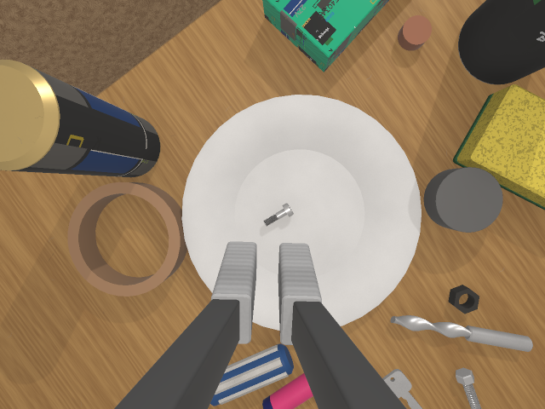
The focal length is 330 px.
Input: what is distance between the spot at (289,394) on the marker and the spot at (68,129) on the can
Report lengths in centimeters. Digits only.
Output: 25.6
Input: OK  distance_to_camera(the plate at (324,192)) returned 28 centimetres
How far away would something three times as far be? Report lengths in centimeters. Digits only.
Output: 84
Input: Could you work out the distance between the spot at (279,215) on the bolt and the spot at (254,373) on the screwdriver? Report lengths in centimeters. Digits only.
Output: 13.2
